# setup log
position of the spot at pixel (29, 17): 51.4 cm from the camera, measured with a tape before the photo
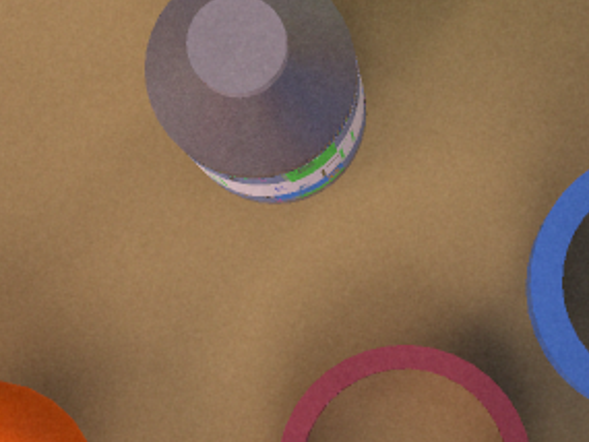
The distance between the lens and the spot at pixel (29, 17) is 51.4 cm.
